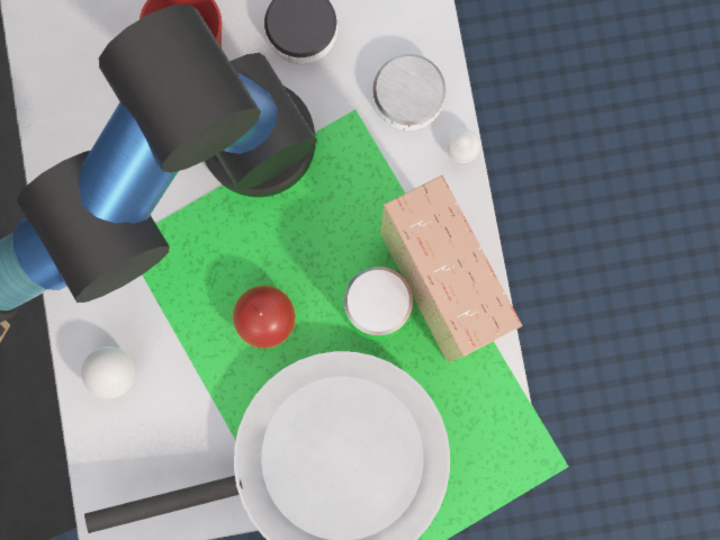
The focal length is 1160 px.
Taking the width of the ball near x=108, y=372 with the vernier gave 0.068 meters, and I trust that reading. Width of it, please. 0.068 meters
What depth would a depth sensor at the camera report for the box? ~1.344 meters
